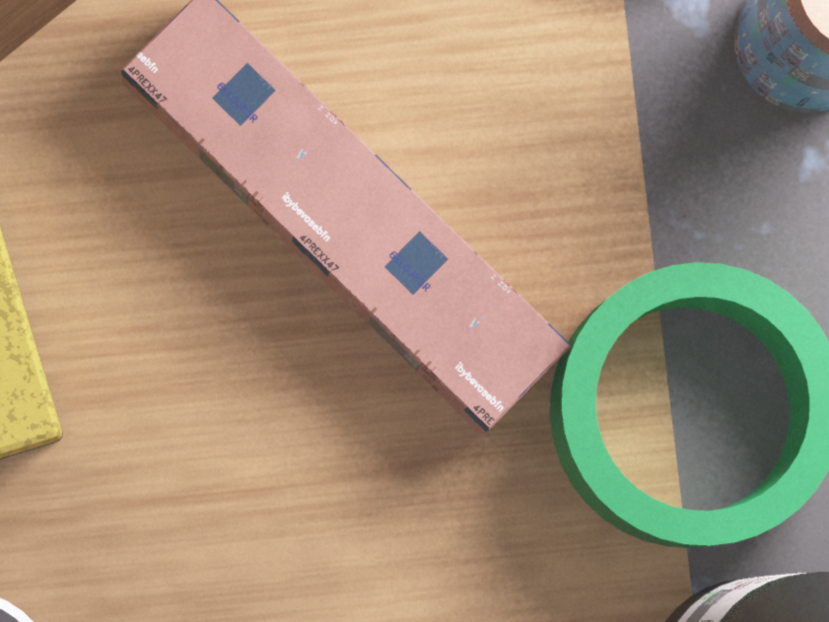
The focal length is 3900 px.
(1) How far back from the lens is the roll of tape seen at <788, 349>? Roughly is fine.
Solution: 1.4 m
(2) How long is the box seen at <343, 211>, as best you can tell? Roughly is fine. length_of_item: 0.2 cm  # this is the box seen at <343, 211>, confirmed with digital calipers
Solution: That 0.2 cm doesn't fit this picture. I'd estimate 0.2 m.
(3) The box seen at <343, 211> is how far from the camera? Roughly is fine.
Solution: 1.4 m
